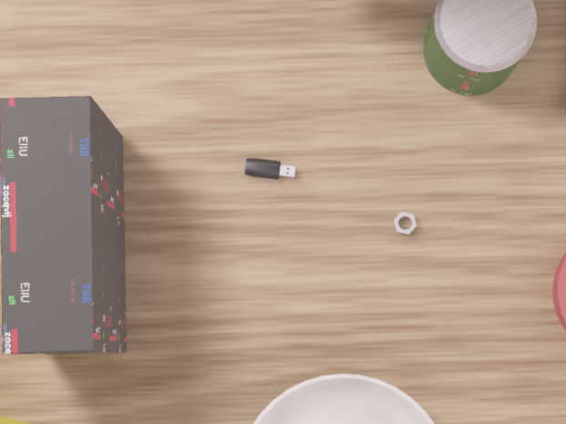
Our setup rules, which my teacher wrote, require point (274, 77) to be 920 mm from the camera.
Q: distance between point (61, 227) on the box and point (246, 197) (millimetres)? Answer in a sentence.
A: I'd say 229 mm.
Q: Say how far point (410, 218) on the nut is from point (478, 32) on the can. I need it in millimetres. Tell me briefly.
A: Straight line: 166 mm.
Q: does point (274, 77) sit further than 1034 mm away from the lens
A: yes
